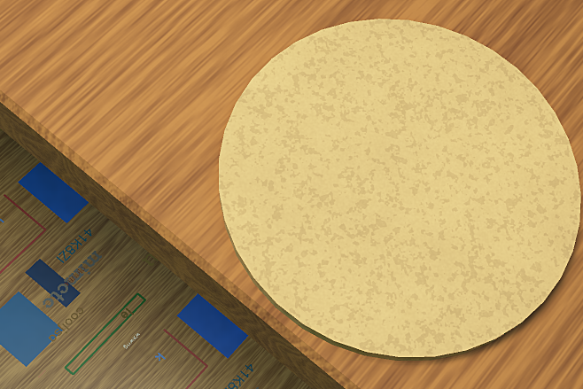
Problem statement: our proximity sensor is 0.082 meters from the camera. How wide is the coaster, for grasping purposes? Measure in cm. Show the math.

Depth ~ 22.4 cm
Edges: (219, 189), (579, 189)
Apparent span = 579 - 219 = 360 px
Focal length ~ 860 px
Real span = depth * apparent span / focal length = 22.4 * 360 / 860 = 9.4 cm
